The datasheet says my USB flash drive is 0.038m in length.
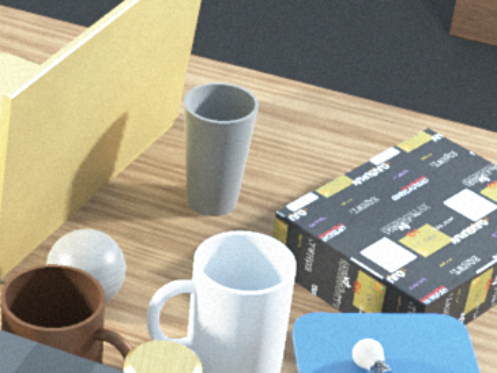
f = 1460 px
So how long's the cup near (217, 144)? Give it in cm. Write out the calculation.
Depth ≈ 132.0 cm
Edges: (221, 83), (221, 214)
Size in the image = 214 - 83 = 131 px
True size = depth · size in the image / focal length = 132.0 · 131 / 1460 = 11.8 cm
